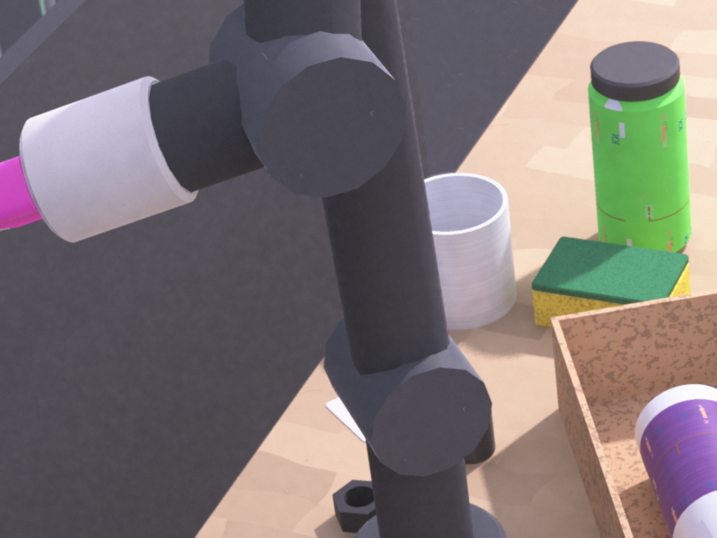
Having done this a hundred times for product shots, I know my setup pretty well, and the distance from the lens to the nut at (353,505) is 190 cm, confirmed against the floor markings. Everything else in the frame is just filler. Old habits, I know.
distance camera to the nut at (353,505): 190 cm
